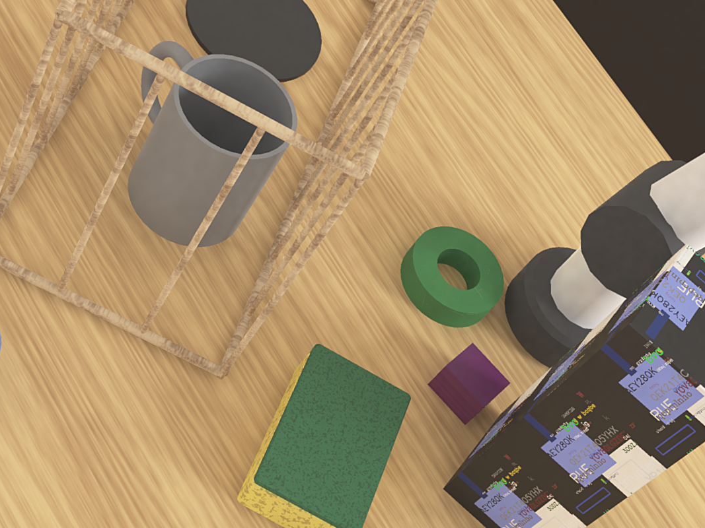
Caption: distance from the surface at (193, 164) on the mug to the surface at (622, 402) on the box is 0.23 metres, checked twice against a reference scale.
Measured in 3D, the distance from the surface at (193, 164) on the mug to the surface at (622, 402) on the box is 0.23 metres.
